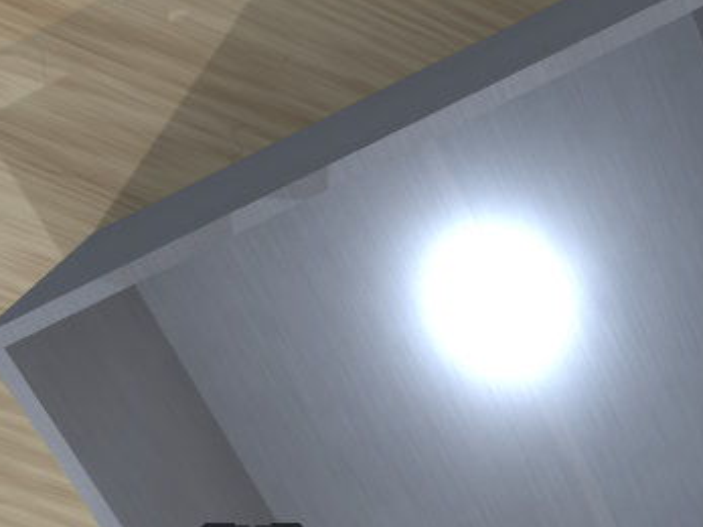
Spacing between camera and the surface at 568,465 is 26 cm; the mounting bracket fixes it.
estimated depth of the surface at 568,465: 26 cm.
